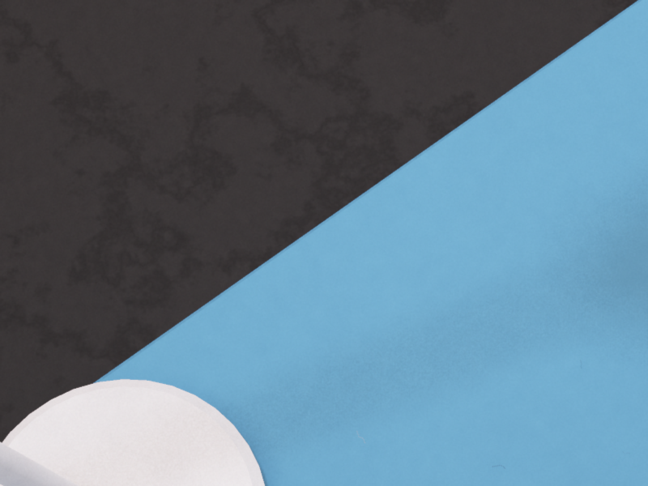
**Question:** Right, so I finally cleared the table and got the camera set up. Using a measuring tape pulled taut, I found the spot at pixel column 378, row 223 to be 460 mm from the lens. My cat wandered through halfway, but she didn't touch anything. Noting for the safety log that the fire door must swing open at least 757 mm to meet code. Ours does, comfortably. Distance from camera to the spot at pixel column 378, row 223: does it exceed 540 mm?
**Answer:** no

